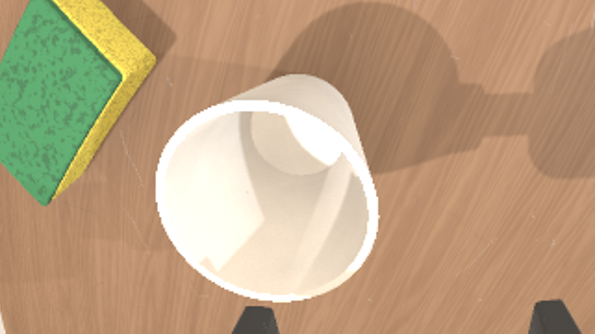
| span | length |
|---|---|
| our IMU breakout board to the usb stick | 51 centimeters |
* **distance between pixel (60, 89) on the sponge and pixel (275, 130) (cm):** 10
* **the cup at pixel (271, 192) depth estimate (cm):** 20
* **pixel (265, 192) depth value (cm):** 20
